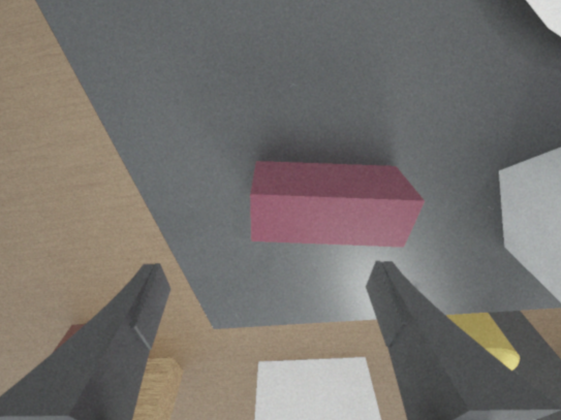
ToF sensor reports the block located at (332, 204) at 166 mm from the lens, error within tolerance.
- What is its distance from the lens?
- 166 mm
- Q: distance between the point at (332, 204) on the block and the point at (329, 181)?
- 22 mm
